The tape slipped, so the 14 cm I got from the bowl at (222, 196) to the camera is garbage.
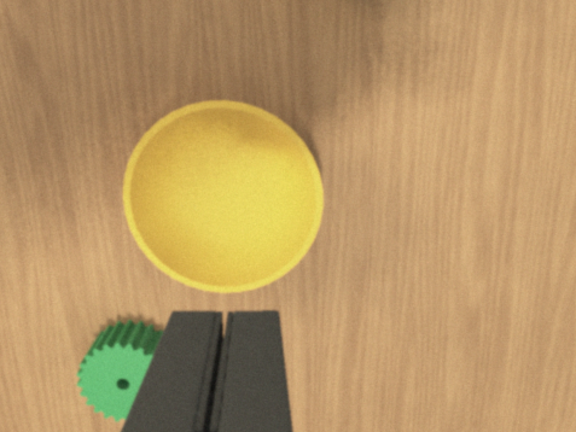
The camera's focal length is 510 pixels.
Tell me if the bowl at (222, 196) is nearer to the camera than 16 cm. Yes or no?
no

